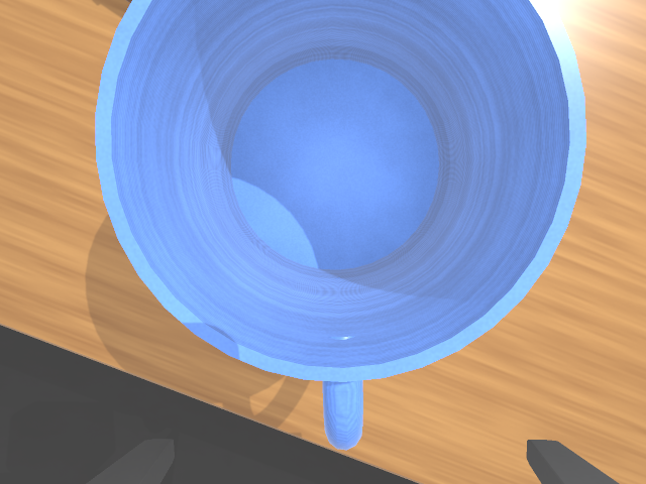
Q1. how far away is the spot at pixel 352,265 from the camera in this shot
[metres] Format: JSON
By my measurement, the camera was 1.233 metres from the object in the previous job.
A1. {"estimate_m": 0.185}

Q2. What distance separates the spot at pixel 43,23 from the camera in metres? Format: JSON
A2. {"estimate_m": 0.178}

